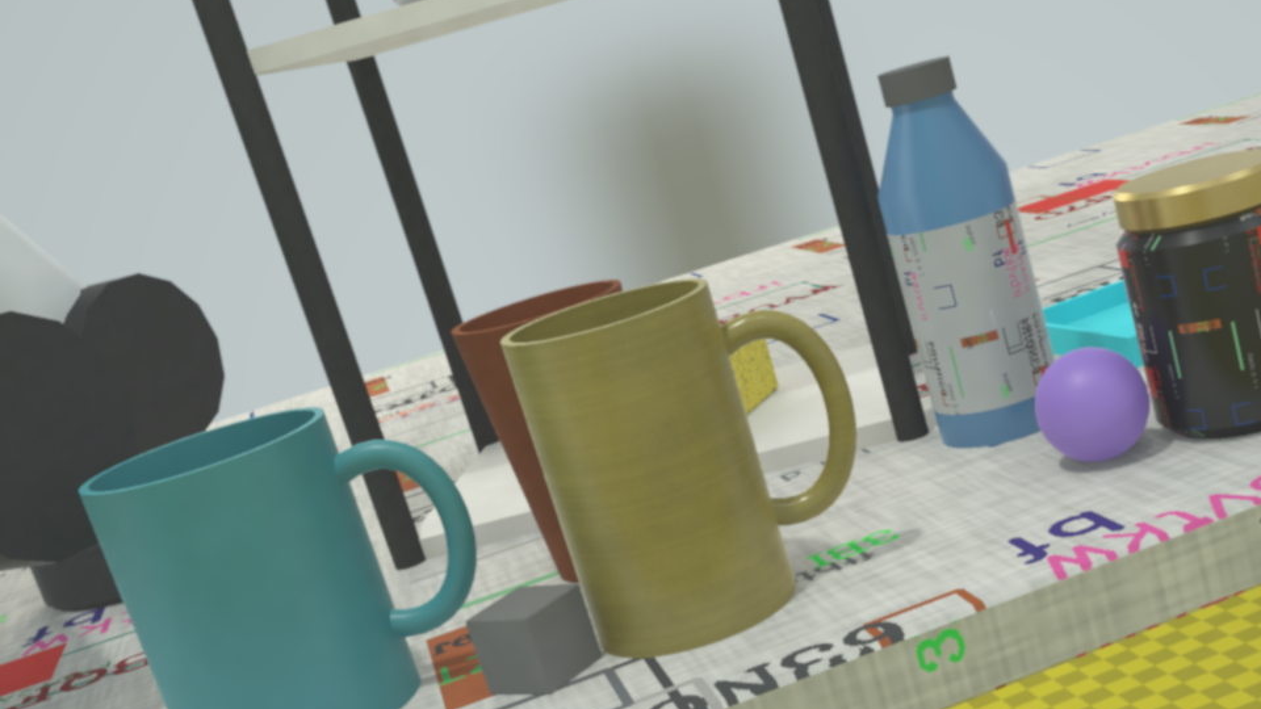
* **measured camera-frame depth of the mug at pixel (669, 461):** 0.556 metres
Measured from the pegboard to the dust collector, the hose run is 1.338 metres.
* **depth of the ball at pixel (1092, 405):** 0.625 metres
